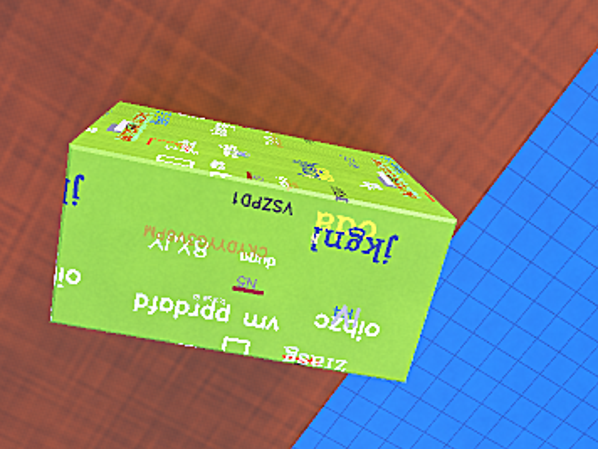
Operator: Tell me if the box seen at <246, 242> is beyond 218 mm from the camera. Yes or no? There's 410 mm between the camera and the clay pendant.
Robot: No.
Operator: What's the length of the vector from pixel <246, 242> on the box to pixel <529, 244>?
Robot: Approx. 999 mm.
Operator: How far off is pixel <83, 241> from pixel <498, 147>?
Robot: Approx. 140 mm.
